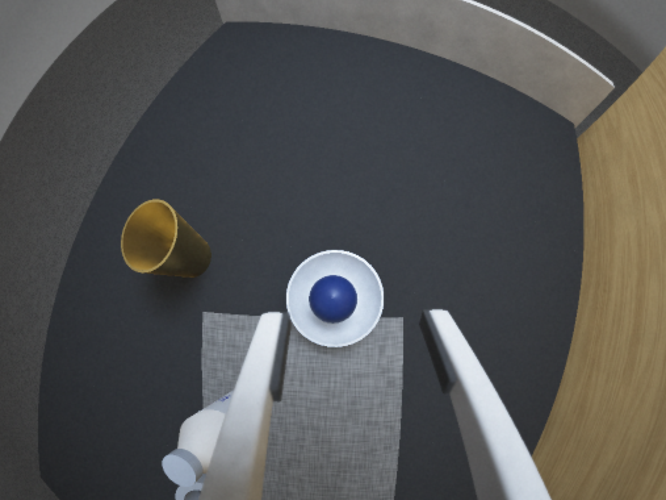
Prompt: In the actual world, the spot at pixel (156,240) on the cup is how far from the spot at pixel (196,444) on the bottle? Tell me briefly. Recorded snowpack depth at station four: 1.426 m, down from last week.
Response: Looks like 0.261 m.

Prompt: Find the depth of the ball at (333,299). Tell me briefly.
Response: About 0.292 m.

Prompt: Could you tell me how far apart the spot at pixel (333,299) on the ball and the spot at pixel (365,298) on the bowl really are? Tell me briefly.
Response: Approximately 0.068 m.

